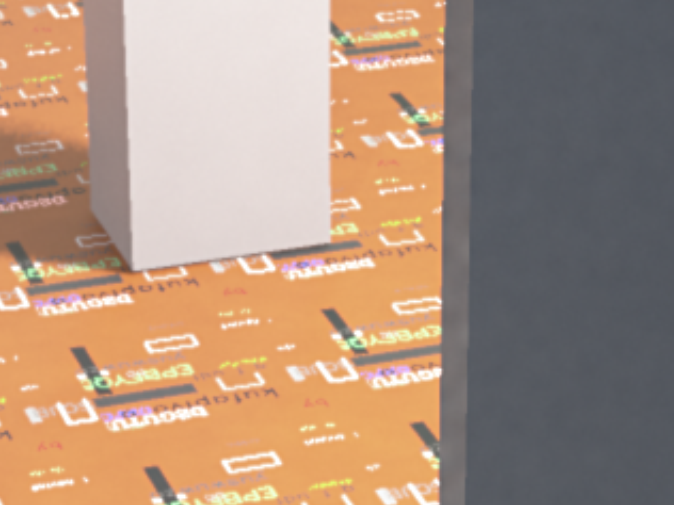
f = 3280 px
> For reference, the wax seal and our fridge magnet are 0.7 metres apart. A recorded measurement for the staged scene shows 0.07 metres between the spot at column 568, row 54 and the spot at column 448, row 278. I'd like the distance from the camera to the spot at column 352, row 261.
around 3.6 metres
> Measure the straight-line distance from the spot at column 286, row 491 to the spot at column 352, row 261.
around 0.522 metres
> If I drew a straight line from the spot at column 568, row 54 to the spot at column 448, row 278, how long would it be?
0.07 metres
